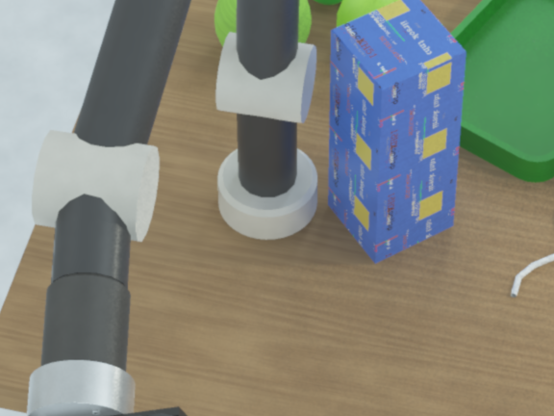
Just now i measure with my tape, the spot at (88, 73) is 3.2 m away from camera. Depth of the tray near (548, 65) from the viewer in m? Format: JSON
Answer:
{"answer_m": 2.19}
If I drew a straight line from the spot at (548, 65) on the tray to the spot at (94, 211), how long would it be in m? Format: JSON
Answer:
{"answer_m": 0.7}
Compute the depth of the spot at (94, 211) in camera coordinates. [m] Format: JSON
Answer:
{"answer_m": 1.59}
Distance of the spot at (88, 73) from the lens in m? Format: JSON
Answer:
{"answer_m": 3.2}
